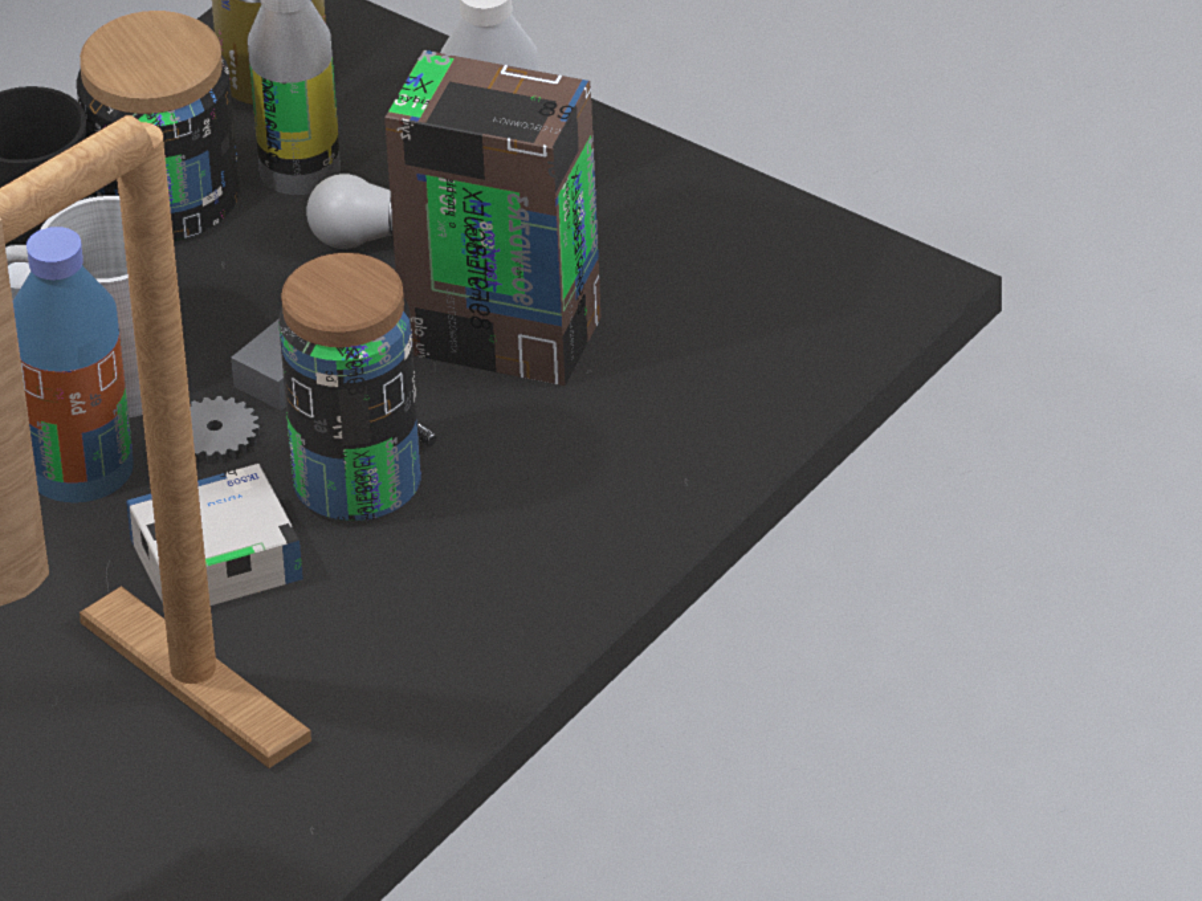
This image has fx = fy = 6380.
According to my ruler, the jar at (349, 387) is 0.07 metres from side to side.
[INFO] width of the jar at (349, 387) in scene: 0.07 metres
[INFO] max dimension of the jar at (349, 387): 0.15 metres
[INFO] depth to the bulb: 3.64 metres
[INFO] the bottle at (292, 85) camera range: 3.65 metres
